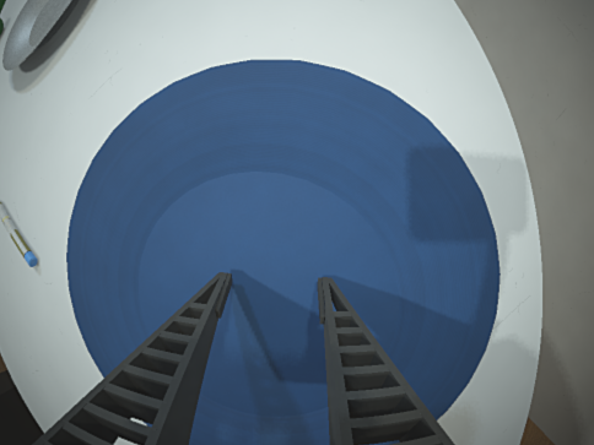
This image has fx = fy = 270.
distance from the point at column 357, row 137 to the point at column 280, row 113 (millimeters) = 37
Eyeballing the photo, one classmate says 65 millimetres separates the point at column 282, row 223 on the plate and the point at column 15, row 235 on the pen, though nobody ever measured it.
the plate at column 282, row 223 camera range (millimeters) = 126
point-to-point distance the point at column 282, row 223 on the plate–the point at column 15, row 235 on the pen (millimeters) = 239
